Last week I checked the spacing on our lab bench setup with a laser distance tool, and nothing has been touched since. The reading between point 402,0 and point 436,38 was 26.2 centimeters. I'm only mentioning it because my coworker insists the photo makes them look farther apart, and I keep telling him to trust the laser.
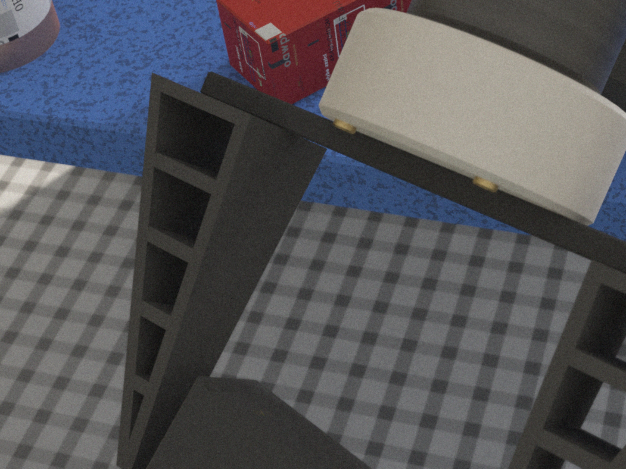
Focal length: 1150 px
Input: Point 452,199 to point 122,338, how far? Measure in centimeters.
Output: approximately 115 centimeters
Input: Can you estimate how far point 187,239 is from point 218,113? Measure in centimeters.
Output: approximately 3 centimeters
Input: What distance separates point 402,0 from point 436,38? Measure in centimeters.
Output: 26.2 centimeters
